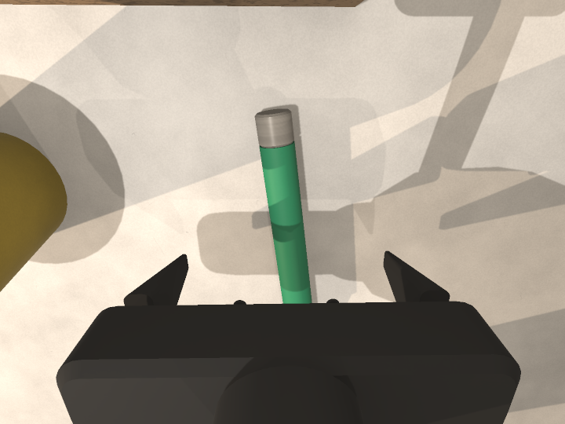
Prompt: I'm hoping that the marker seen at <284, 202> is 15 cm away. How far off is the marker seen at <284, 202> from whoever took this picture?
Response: Approximately 16.7 cm

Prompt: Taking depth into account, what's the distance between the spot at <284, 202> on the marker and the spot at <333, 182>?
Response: Approximately 3.1 cm

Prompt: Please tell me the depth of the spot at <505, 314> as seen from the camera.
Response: Approximately 21.4 cm

